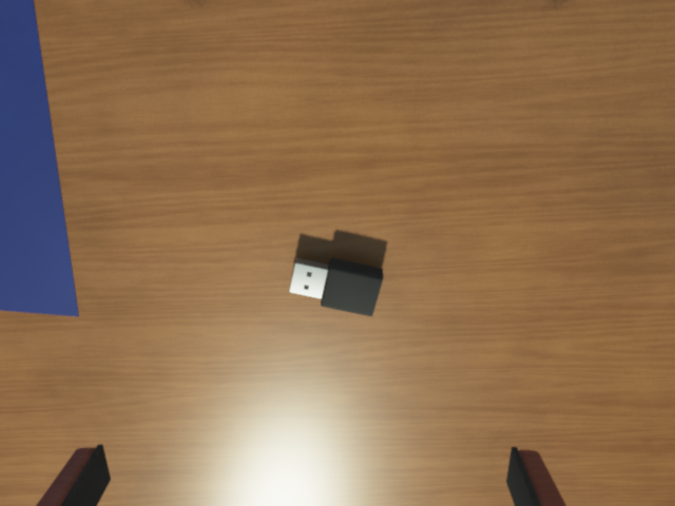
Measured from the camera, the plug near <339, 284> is 184 millimetres away.
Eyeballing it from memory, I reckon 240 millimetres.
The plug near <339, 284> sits 184 millimetres from the camera.
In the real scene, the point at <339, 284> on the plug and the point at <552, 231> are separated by 77 millimetres, point to point.
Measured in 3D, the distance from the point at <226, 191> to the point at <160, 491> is 149 millimetres.
